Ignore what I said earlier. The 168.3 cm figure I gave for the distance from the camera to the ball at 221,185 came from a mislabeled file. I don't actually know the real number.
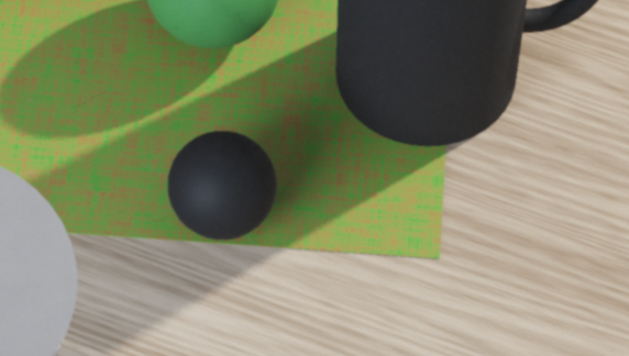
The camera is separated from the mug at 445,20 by 90.4 cm.
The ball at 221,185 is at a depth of 91.5 cm.
